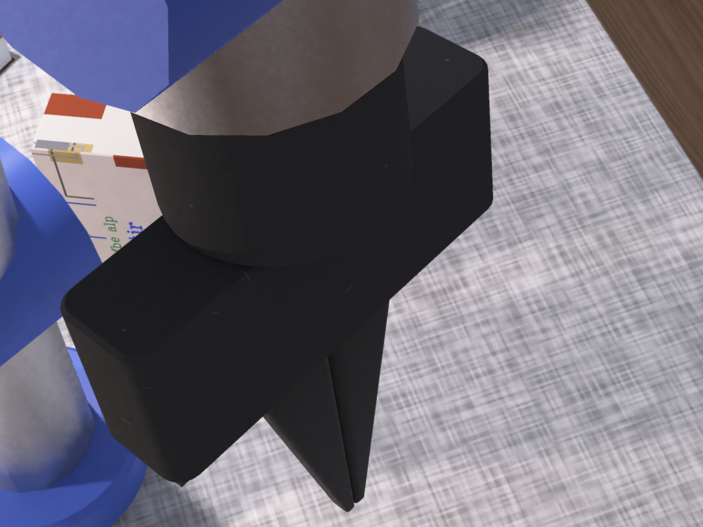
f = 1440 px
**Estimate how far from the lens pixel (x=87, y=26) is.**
around 26.9 centimeters

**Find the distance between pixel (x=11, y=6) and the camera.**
around 29.1 centimeters

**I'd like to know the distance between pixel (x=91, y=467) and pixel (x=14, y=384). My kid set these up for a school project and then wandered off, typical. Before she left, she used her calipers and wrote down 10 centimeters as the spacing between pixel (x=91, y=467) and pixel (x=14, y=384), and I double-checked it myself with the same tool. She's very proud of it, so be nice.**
10 centimeters

